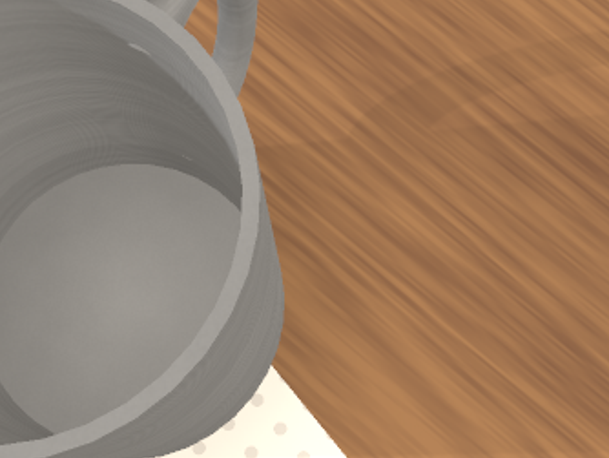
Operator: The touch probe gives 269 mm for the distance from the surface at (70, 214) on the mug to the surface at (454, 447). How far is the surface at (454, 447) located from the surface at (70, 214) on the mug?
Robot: 269 mm
